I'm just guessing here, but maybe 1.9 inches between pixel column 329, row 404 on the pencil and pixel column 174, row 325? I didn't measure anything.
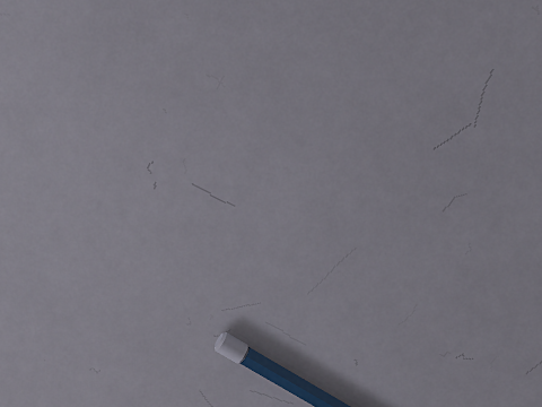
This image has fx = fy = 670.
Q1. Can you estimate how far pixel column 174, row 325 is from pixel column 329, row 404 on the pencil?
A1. 2.5 inches

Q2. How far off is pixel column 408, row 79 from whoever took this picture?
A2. 8.3 inches

